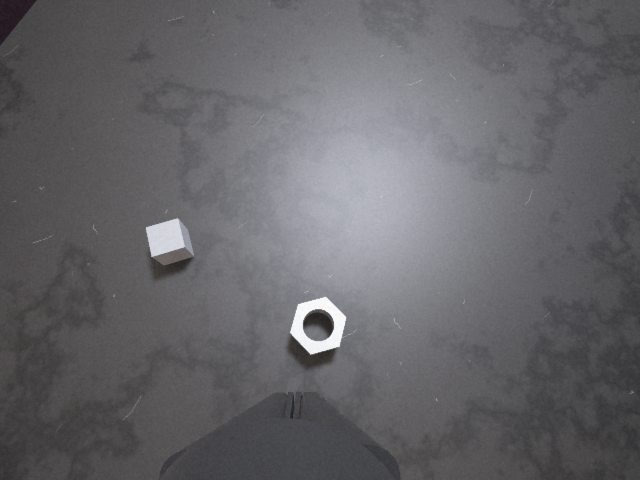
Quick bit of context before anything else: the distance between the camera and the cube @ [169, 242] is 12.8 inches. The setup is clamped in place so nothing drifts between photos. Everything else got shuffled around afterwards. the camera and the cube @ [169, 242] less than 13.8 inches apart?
yes

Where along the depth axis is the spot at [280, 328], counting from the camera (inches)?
13.1 inches

